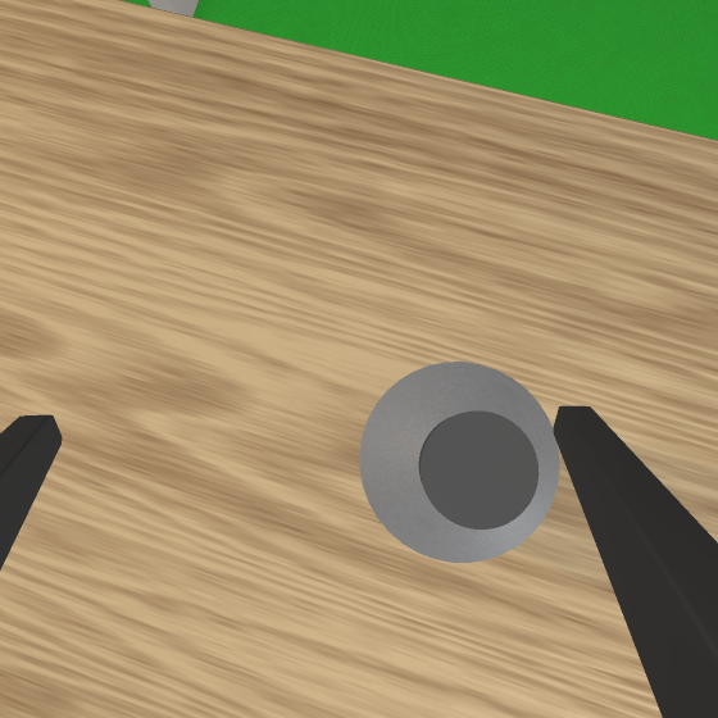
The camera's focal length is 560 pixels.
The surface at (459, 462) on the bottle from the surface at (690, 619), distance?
About 7.3 centimetres.
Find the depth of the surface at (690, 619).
About 7.2 centimetres.
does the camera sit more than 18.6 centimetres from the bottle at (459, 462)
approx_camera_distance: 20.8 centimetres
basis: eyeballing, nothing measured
Nope.
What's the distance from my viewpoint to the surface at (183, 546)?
About 31.8 centimetres.
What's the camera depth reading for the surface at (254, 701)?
About 30.4 centimetres.
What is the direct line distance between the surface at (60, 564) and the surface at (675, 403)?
About 36.1 centimetres.
